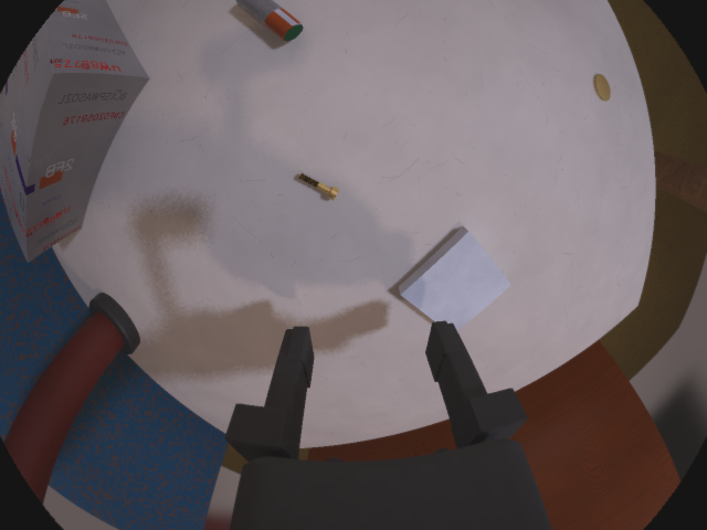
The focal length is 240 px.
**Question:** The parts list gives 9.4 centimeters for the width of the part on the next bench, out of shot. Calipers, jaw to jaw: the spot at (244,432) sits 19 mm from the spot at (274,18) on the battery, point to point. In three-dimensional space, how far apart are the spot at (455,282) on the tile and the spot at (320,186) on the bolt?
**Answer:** 10.5 centimeters

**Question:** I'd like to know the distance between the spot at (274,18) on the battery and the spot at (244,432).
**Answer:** That 19 mm doesn't fit this picture. I'd estimate 19.2 centimeters.

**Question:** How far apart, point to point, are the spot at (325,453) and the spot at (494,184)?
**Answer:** 64.6 centimeters

